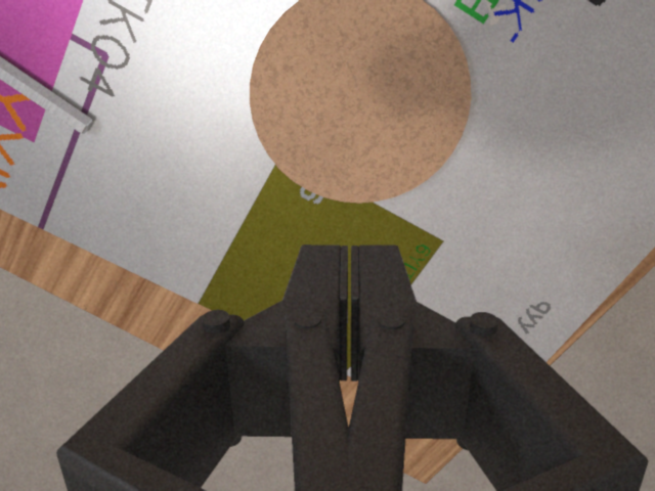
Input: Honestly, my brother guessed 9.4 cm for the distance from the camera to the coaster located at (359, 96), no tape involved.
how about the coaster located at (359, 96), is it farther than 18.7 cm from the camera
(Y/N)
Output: Y.
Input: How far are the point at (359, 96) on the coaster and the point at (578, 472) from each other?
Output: Roughly 20.7 cm in a straight line.
